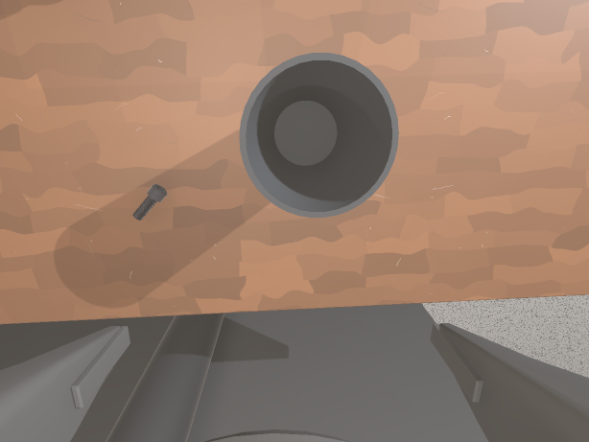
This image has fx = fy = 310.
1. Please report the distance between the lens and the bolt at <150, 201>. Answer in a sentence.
In camera coordinates, the bolt at <150, 201> has a depth of 23.7 cm.
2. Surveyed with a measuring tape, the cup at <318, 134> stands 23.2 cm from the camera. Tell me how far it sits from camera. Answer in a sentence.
Along the camera's viewing axis, the cup at <318, 134> is 23.2 cm out.
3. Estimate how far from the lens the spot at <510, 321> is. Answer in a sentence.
The spot at <510, 321> has a depth from the camera of 102.8 cm.
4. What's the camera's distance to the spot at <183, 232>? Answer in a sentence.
The camera is separated from the spot at <183, 232> by 25.5 cm.
